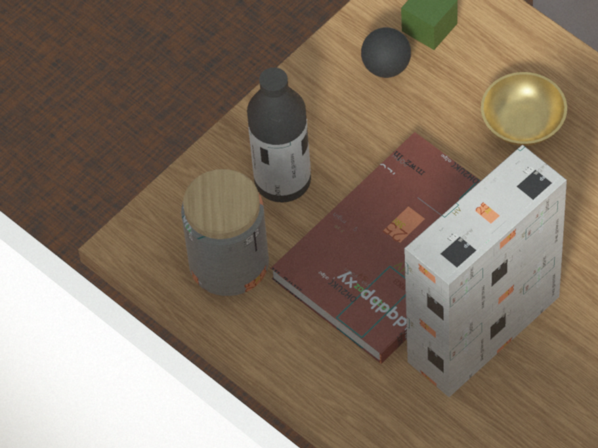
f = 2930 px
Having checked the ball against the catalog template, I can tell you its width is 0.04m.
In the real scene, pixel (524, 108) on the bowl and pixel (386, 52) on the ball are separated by 0.12m, point to point.
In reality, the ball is 0.04m wide.
